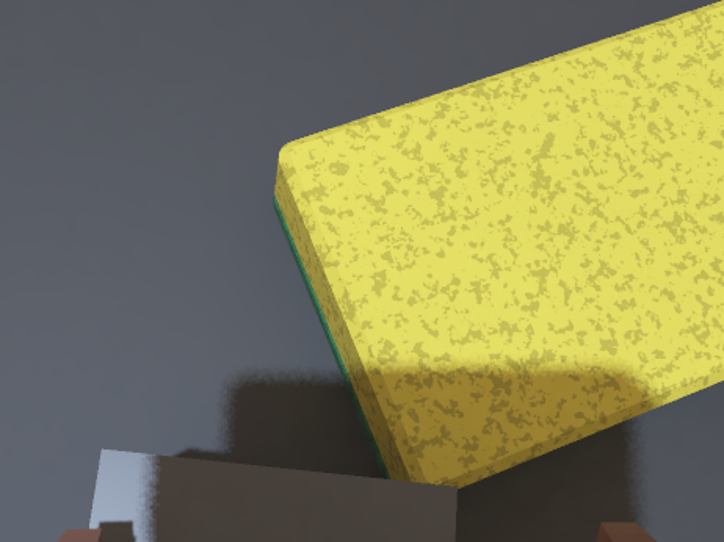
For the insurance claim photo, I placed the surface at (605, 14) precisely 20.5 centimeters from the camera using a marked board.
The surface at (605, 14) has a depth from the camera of 20.5 centimeters.
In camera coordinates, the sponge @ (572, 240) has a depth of 15.7 centimeters.
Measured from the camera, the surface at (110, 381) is 16.2 centimeters away.
